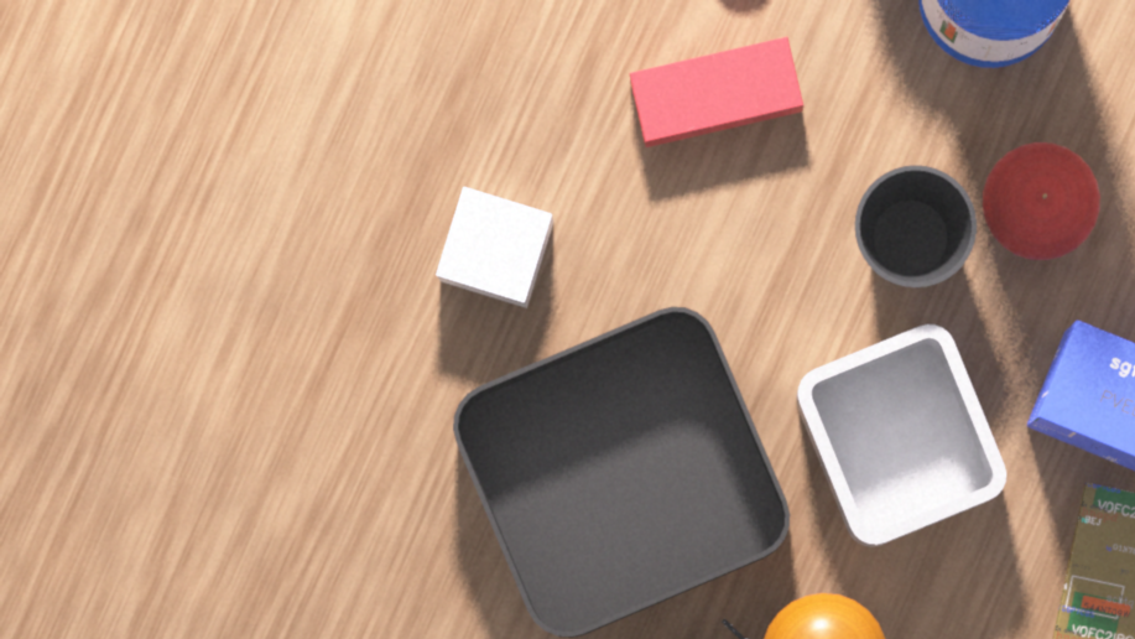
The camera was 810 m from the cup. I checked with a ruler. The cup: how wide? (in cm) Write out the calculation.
810 m can't be right, so I'll go by the picture.
Depth ≈ 366.3 cm
Edges: (872, 183), (958, 269)
Apparent span = sqrt((958 - 872)^2 + (269 - 183)^2) = 122 px
Focal length ≈ 6130 px
Actual span = depth * apparent span / focal length = 366.3 * 122 / 6130 = 7.3 cm
